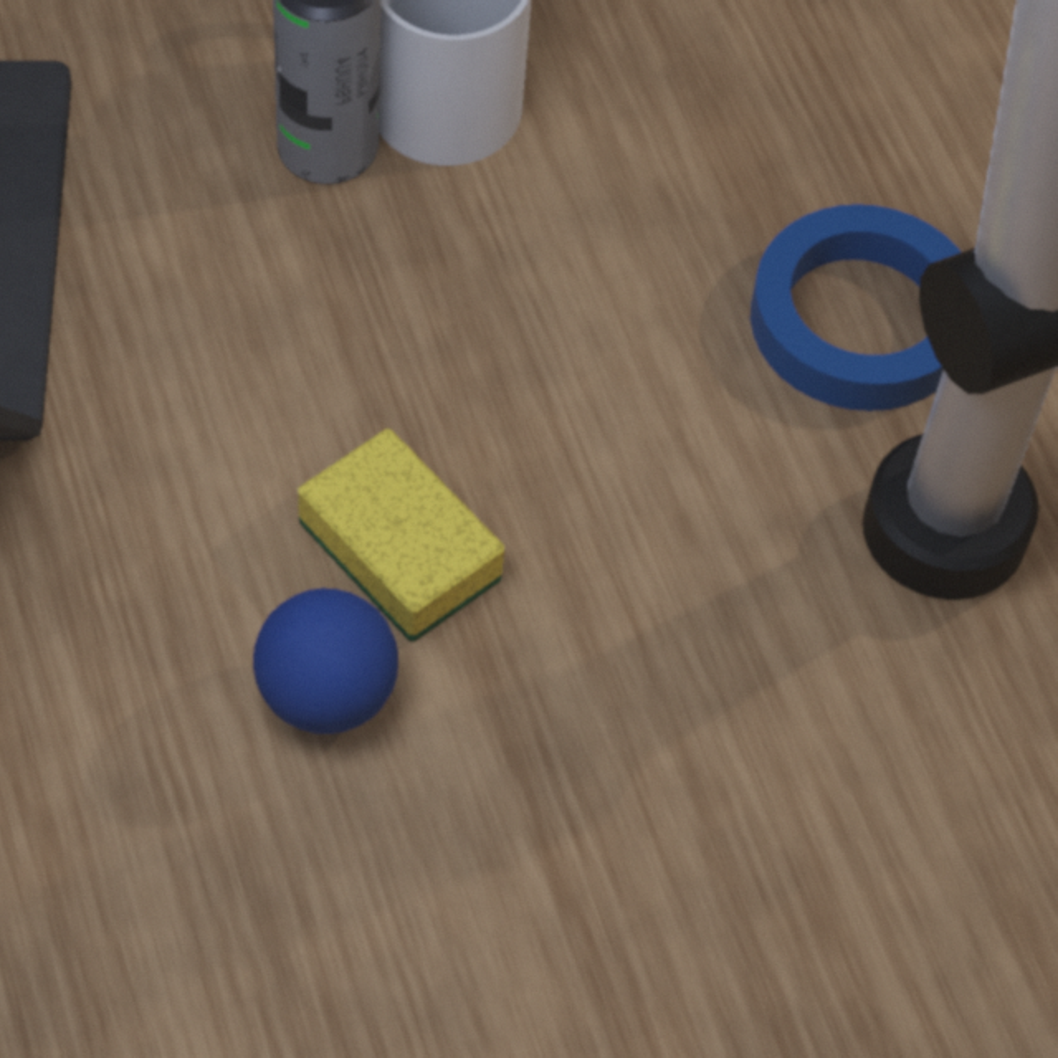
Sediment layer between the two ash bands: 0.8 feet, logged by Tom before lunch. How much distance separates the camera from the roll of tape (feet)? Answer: 4.6 feet
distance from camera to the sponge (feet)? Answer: 4.4 feet
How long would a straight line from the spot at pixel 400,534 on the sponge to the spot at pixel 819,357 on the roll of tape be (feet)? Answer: 0.8 feet
